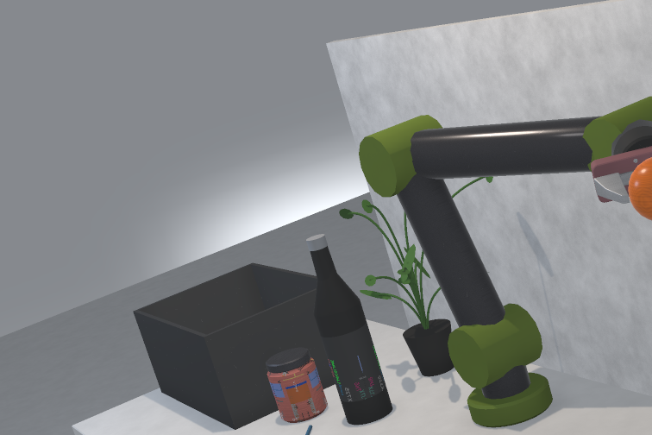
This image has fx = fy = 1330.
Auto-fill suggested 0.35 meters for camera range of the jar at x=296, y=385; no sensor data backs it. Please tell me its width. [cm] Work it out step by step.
Distance ≈ 216.4 cm
Edge pixels: (274, 392), (319, 377)
Apparent span = √((319 - 274)² + (392 - 377)²) = 47 px
Real span = distance × apparent span / focal length = 216.4 × 47 / 1330 = 7.6 cm
